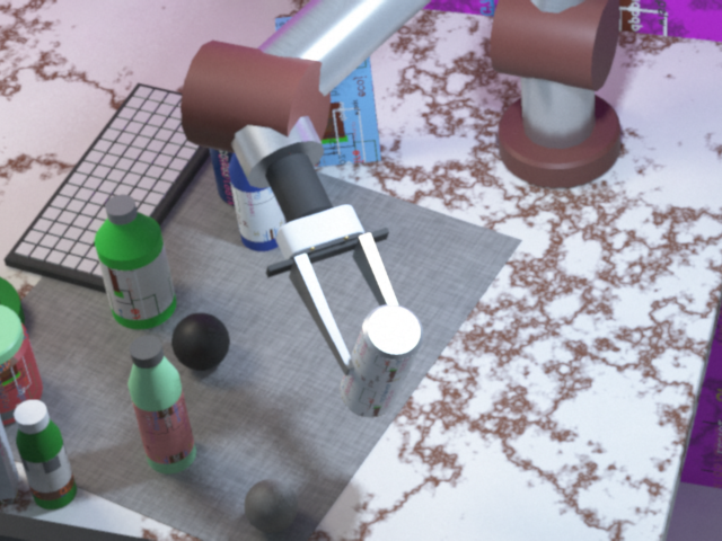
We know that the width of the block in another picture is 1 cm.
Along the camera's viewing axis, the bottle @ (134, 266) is 215 cm out.
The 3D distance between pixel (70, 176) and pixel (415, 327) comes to 64 cm.
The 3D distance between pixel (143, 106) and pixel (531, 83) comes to 46 cm.
